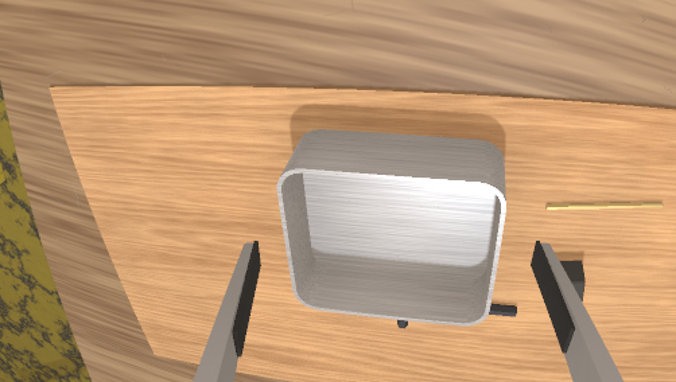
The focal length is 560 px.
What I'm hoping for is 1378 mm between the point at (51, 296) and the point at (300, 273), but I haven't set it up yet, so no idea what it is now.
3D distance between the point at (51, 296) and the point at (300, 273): 1787 mm
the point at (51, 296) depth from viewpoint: 1757 mm
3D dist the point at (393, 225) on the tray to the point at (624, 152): 121 mm
